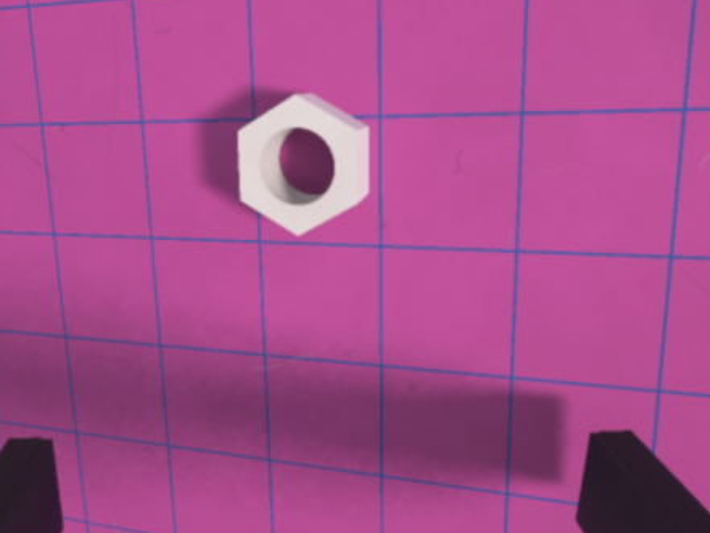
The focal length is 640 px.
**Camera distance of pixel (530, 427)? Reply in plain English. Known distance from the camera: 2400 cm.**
2400 cm can't be right. It looks like about 15.2 cm.

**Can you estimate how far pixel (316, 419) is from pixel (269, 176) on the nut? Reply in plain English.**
The distance is about 6.3 cm.

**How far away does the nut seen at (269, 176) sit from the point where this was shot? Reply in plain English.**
About 13.9 cm from the camera.

